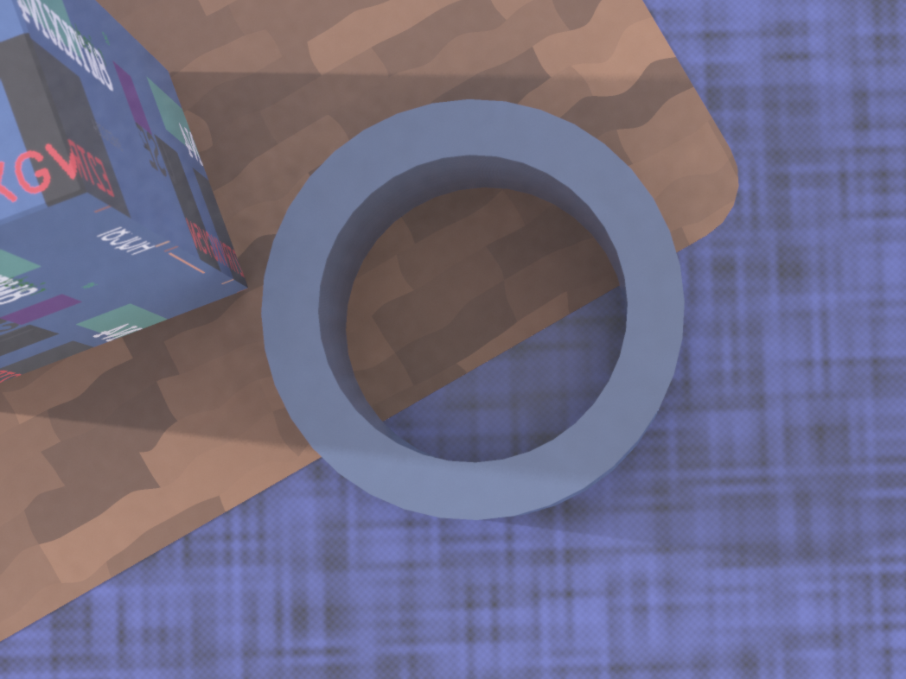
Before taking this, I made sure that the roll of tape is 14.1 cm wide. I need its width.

14.1 cm, as you mentioned.

